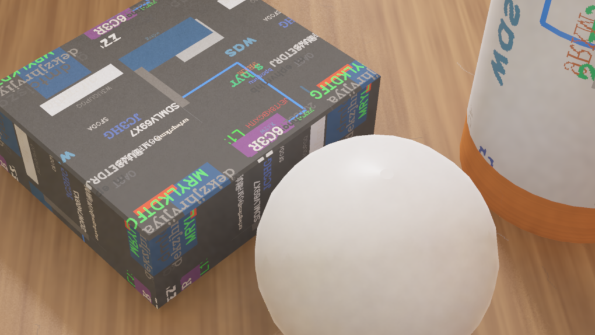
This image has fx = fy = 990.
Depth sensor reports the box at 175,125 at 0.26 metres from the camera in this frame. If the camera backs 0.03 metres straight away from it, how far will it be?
0.29 metres
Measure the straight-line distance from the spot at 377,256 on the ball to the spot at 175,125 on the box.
0.078 metres
